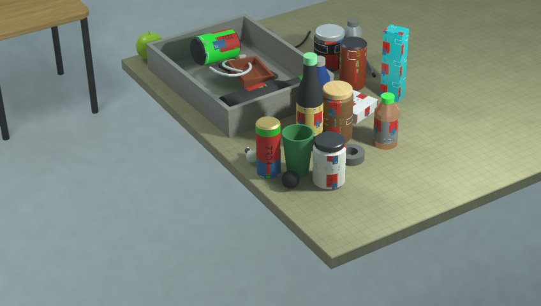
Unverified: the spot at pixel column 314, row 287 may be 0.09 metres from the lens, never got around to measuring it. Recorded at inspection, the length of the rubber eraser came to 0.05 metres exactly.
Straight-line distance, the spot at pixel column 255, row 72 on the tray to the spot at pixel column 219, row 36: 0.13 metres.
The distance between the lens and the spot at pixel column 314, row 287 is 3.39 metres.
